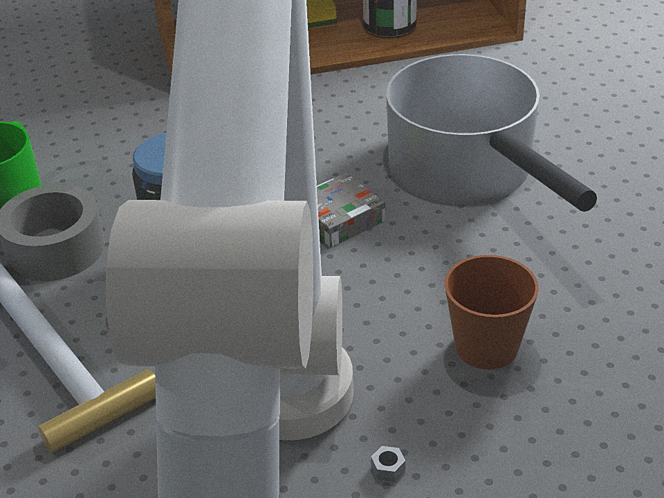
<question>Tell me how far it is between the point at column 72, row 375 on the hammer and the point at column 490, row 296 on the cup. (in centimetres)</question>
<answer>39.8</answer>
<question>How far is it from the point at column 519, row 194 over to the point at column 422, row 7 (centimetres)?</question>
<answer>44.1</answer>
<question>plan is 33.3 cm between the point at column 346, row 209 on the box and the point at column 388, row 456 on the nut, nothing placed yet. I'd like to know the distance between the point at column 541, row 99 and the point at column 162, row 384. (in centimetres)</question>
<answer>92.9</answer>
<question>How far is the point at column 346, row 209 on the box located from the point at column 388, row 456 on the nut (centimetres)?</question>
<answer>32.4</answer>
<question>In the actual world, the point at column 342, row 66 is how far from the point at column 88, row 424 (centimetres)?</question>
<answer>66.7</answer>
